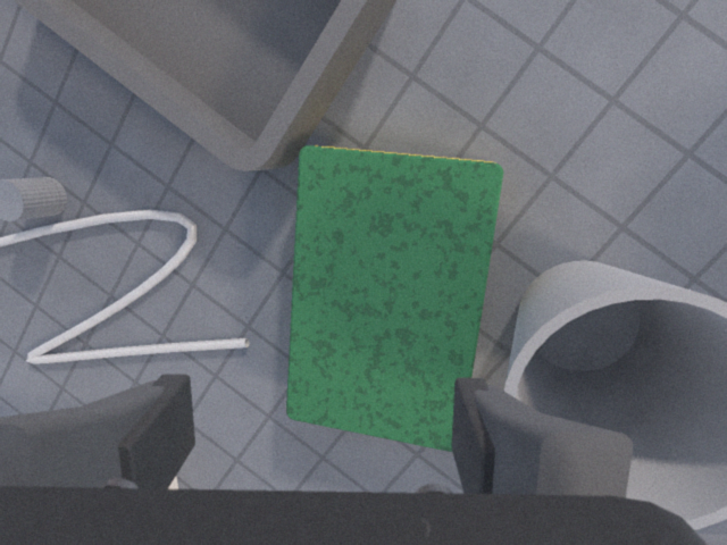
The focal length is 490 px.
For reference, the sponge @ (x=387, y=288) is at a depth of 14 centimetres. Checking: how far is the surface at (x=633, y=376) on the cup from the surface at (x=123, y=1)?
About 19 centimetres.
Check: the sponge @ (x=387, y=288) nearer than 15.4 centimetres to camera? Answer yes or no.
Yes.
